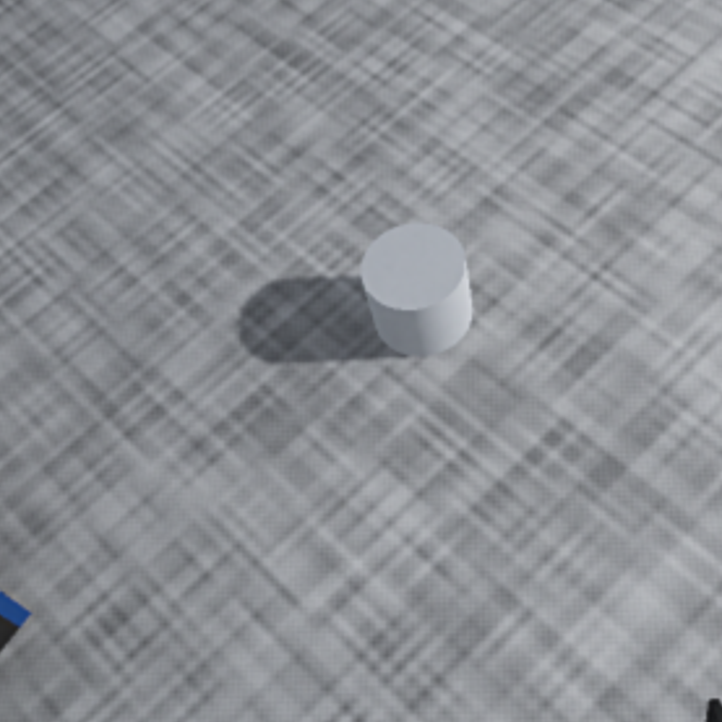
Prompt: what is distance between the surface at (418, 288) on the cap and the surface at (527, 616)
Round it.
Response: 9 centimeters

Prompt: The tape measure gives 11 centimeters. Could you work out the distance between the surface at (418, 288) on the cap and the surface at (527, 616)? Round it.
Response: 11 centimeters

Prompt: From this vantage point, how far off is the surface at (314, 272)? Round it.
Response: 38 centimeters

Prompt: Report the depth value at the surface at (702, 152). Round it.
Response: 38 centimeters

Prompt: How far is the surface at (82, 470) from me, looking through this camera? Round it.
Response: 36 centimeters

